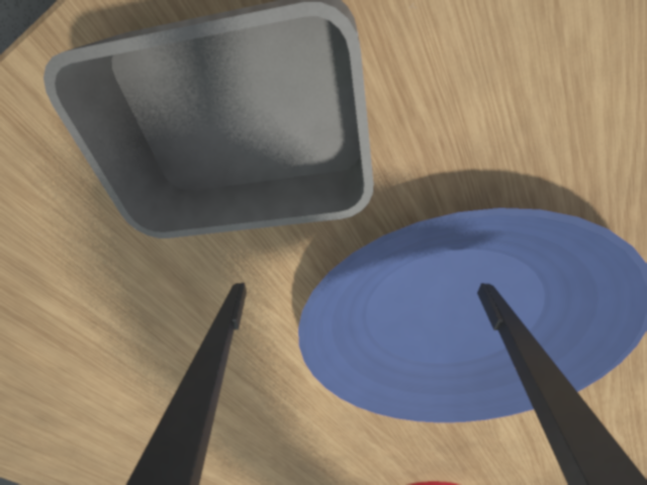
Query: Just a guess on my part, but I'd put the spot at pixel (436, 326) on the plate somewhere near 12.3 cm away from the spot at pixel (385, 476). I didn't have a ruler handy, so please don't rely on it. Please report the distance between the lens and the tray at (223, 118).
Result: approx. 13.5 cm
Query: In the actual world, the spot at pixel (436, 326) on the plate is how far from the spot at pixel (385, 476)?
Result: approx. 24.7 cm
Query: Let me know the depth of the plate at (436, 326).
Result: approx. 20.3 cm
